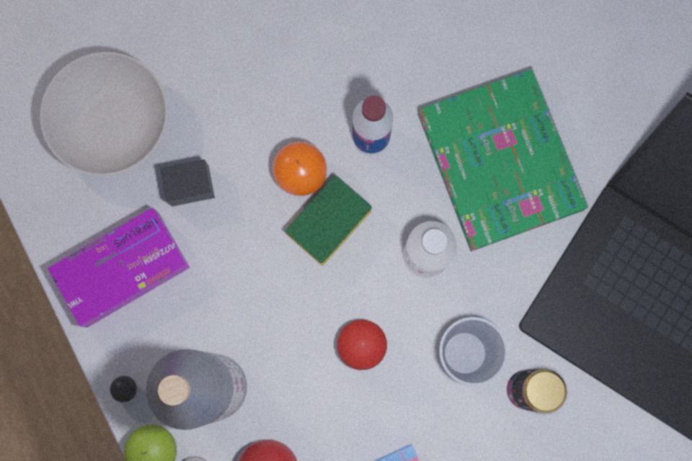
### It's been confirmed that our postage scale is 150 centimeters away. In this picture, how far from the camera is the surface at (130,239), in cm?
Roughly 129.4 centimeters from the viewpoint.

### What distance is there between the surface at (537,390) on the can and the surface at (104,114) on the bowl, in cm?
That's roughly 69.2 centimeters.

